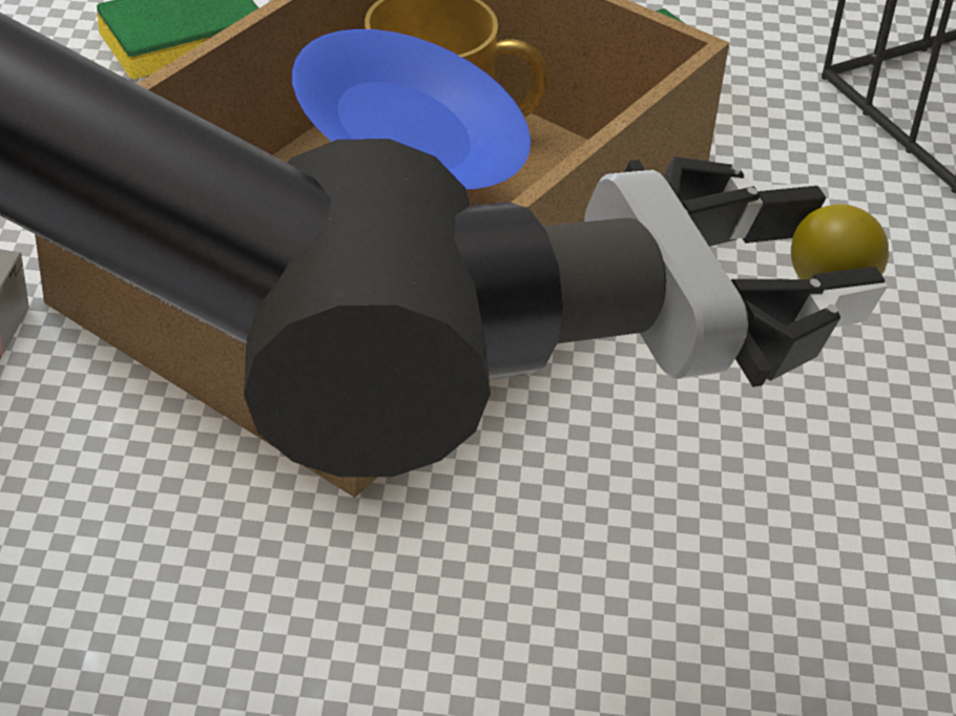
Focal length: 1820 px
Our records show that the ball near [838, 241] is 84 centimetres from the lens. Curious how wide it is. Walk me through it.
Depth ≈ 84.0 cm (from the question)
Endpoints: (791, 243), (887, 237)
Span in the image = √((887 − 791)² + (243 − 237)²) = 96 px
Actual span = depth × span in the image ÷ focal length = 84.0 × 96 ÷ 1820 = 4.4 cm
